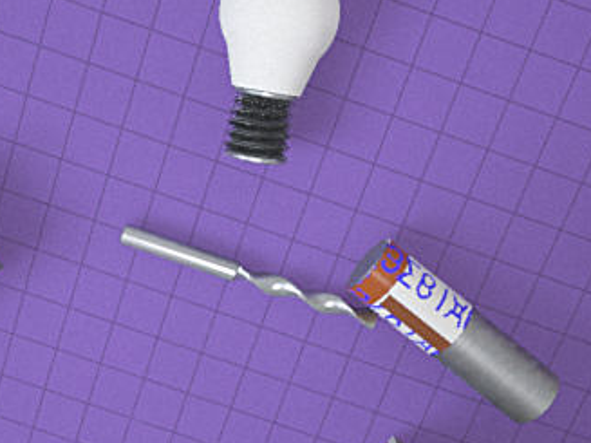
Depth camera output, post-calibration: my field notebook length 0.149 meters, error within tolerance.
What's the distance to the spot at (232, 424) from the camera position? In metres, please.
0.178 meters.
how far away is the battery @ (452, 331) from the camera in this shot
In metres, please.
0.159 meters.
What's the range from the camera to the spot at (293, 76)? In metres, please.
0.145 meters.
